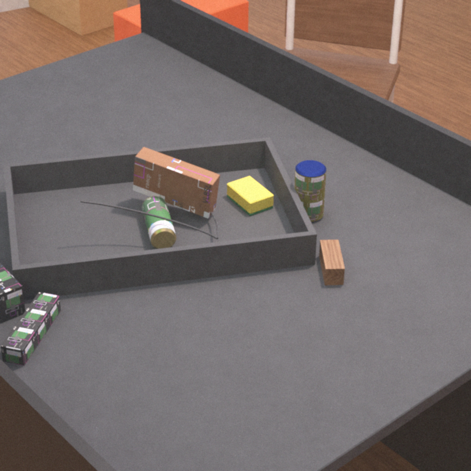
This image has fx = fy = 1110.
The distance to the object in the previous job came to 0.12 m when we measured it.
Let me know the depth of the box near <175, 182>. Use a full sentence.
The depth at the box near <175, 182> is 2.34 m.

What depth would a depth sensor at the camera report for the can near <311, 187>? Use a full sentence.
The range from the camera to the can near <311, 187> is 2.33 m.

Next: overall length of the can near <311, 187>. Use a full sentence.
The true length of the can near <311, 187>, not its pixel size, is 0.12 m.

